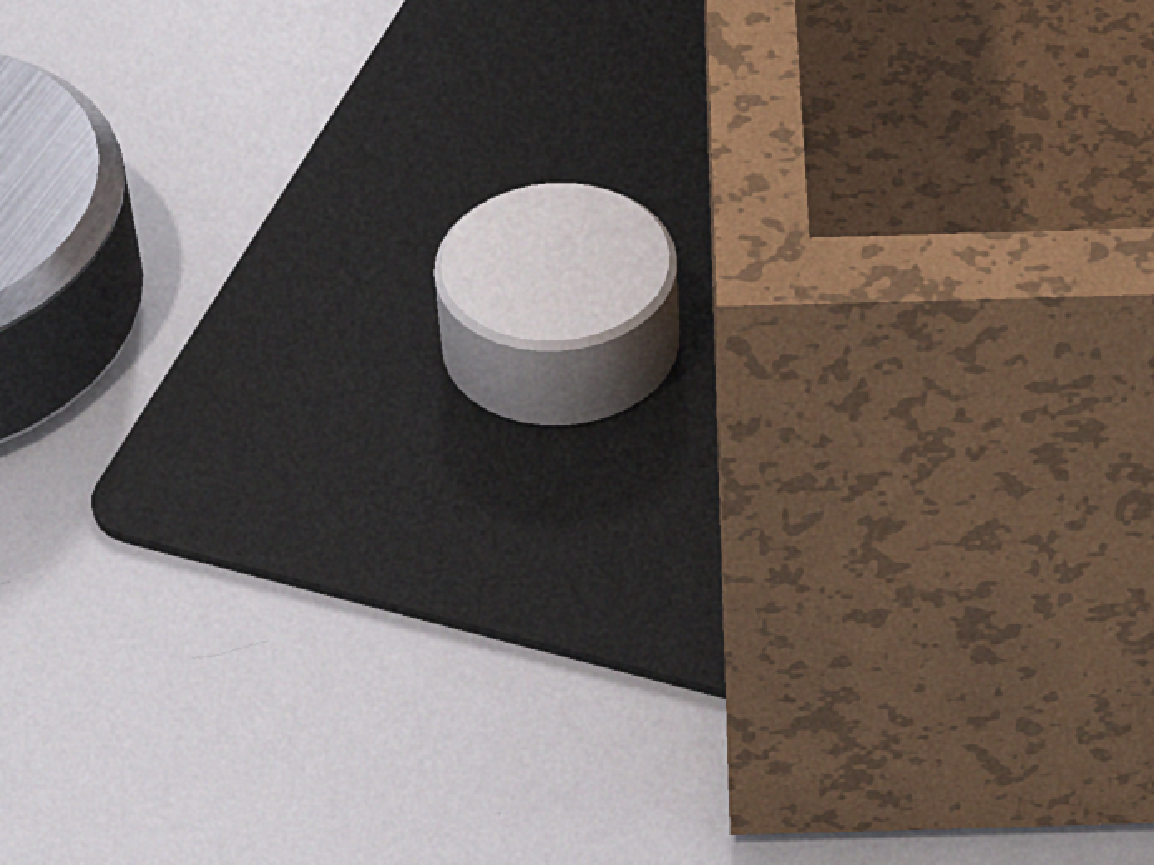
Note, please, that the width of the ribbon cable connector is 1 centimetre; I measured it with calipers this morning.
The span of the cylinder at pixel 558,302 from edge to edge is 4 centimetres.
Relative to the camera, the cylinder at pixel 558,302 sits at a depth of 63 centimetres.
